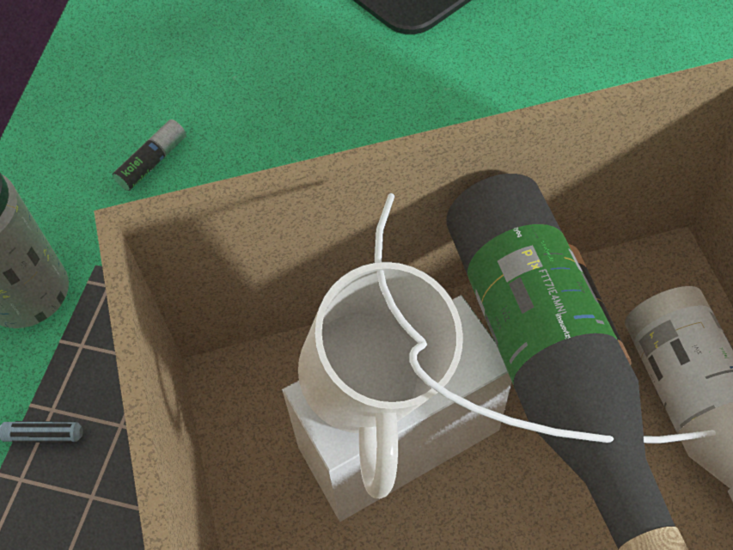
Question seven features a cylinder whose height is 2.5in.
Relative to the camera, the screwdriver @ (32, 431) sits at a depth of 23in.
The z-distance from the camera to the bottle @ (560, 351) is 18in.
